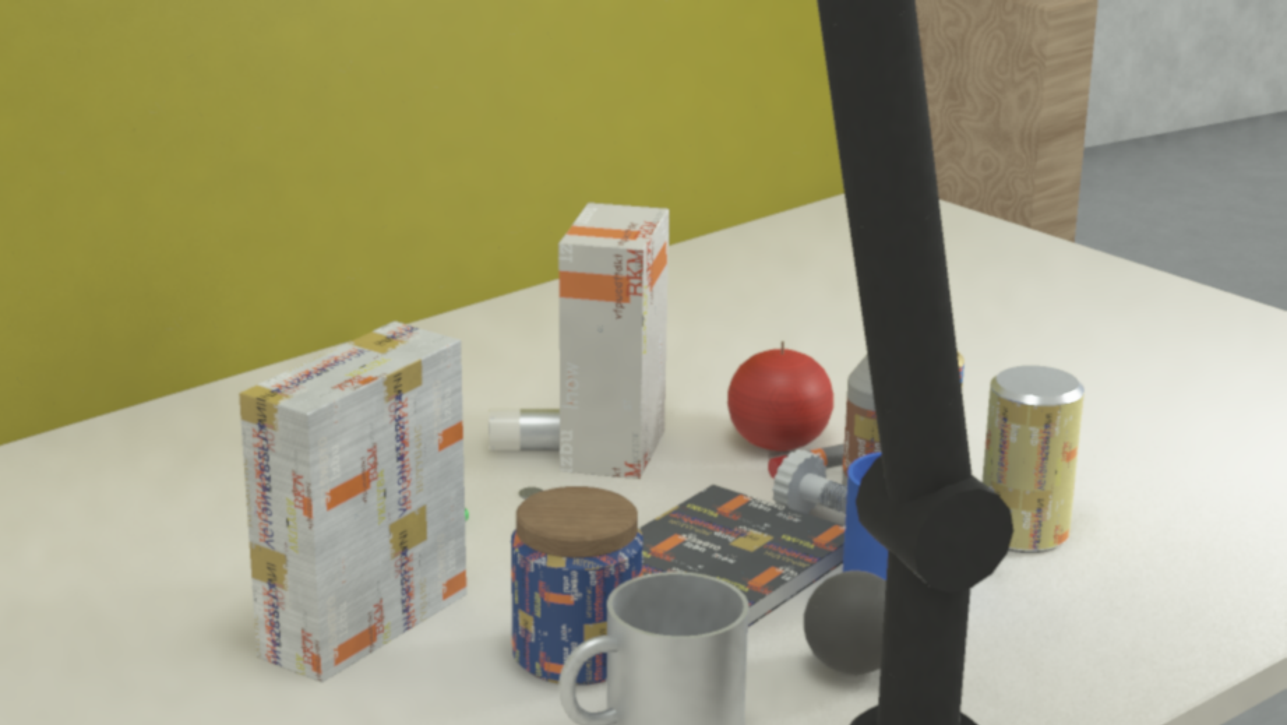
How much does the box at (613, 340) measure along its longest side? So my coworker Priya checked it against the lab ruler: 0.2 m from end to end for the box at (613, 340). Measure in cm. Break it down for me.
Real span = 20.0 cm (your figure)
Answer: 20.0 cm
